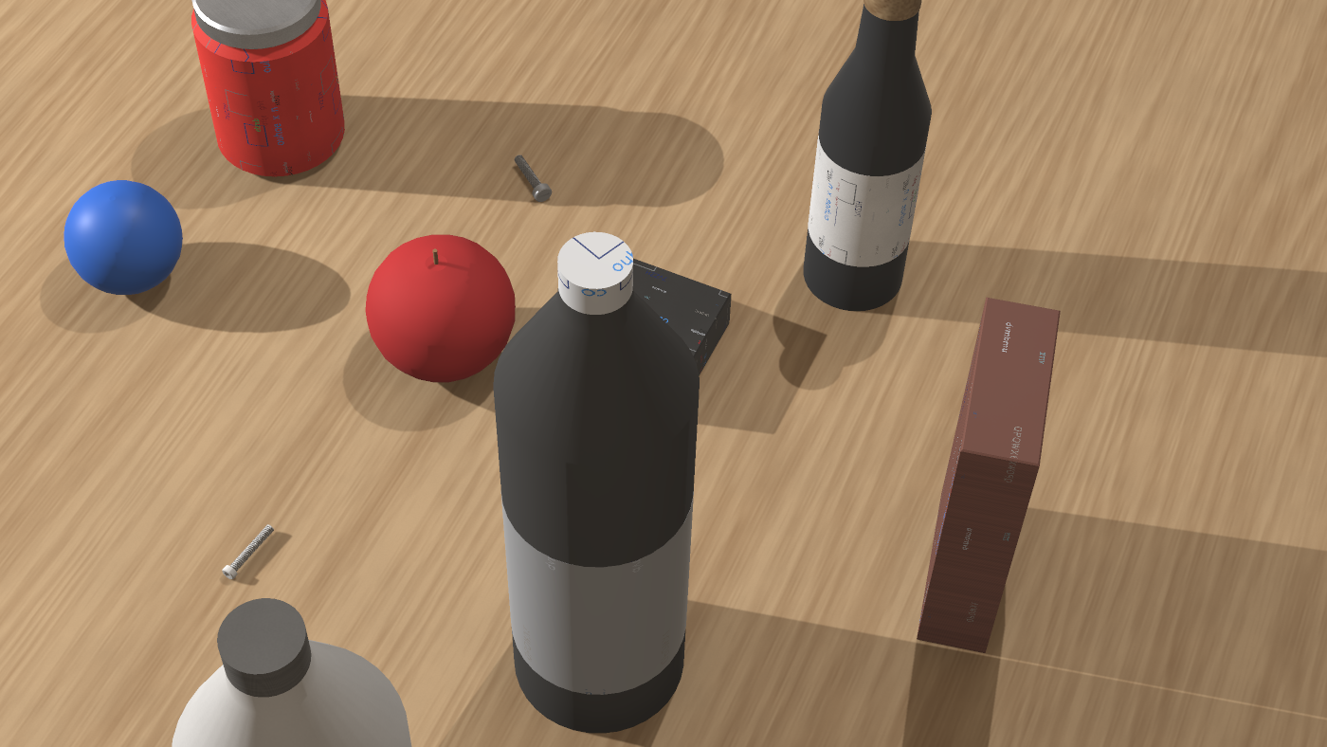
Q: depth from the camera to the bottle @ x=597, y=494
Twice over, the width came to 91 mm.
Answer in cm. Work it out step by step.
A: Physical span = 9.1 cm, as given
Edges: (500, 482), (693, 482)
Span in pixels = 693 - 500 = 193 px
Focal length ≈ 2000 px
Depth = focal length · physical span / span in pixels = 2000 · 9.1 / 193 = 94.3 cm
